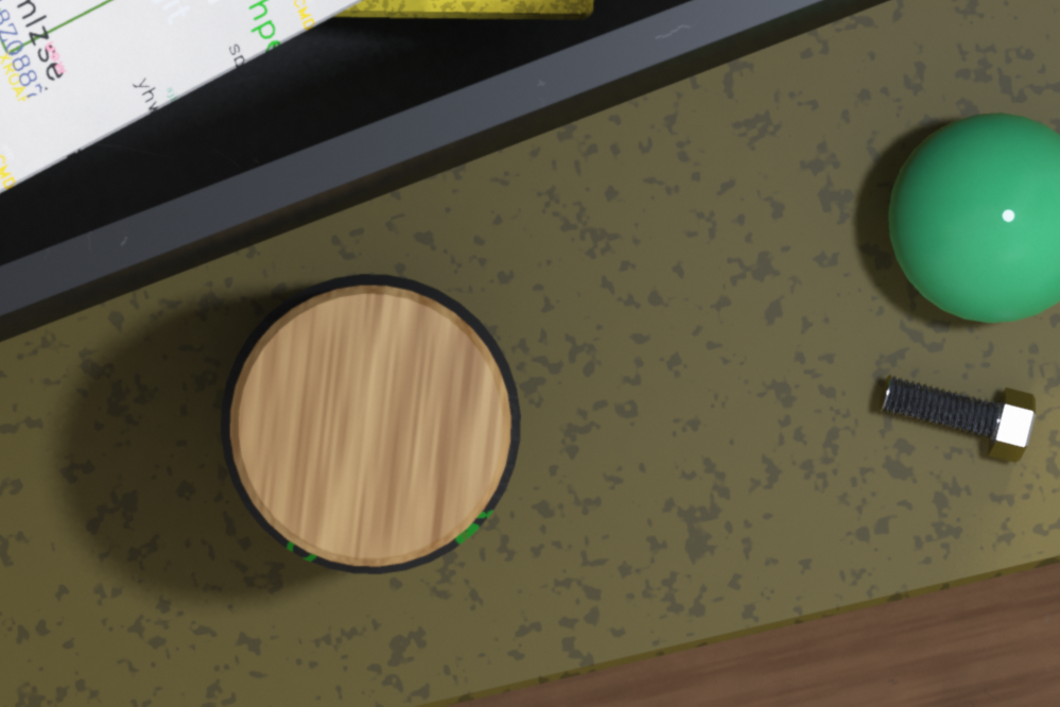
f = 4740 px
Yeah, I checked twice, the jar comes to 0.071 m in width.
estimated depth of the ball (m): 1.166
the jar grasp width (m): 0.071
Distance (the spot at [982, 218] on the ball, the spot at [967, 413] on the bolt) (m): 0.063
